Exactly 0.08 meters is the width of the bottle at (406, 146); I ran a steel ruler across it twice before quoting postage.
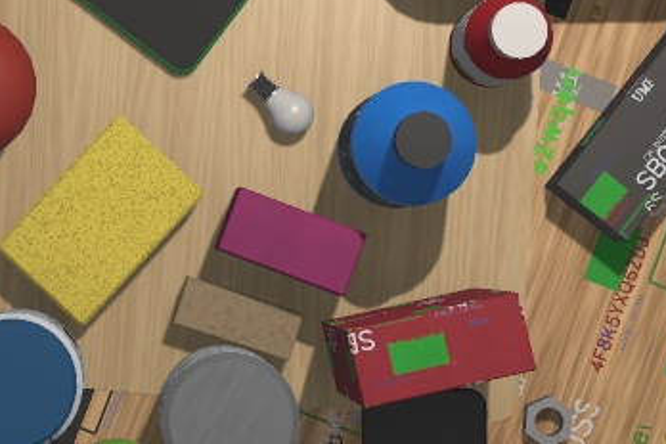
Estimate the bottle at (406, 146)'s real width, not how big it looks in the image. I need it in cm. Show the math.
Actual span ≈ 8.0 cm (from the question)
So the width is 8.0 cm.
